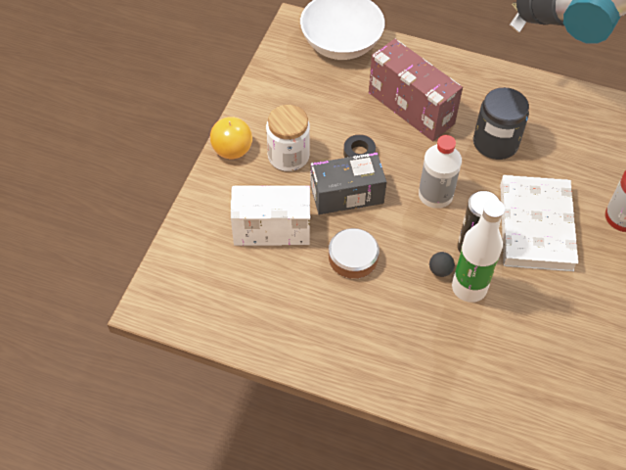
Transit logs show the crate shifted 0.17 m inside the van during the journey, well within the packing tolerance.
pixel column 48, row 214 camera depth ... 2.35 m
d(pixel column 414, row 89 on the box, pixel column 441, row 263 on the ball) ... 0.34 m
